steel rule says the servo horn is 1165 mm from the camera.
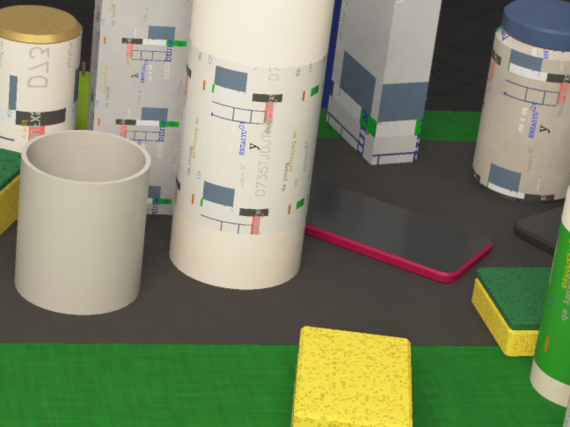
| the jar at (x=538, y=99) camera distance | 1308 mm |
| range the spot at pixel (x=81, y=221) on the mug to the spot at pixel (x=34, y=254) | 42 mm |
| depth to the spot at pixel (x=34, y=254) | 1118 mm |
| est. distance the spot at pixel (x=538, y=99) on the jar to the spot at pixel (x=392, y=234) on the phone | 151 mm |
